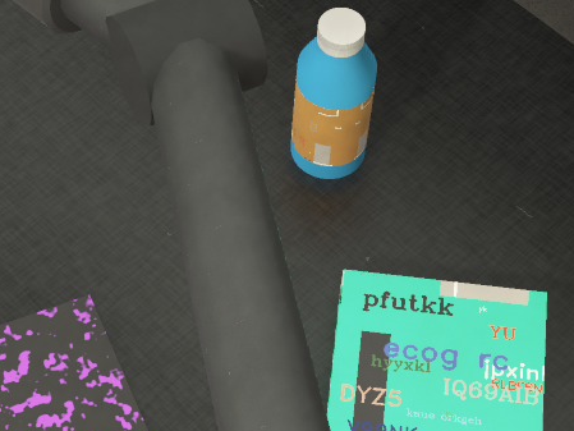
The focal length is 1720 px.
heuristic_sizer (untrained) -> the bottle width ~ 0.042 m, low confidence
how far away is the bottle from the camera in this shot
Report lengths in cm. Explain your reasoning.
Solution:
Physical size ≈ 5.0 cm
Edges: (296, 89), (372, 96)
Size in the image = √((372 - 296)² + (96 - 89)²) = 76 px
Depth = focal length × physical size / size in the image = 1720 × 5.0 / 76 = 113.2 cm
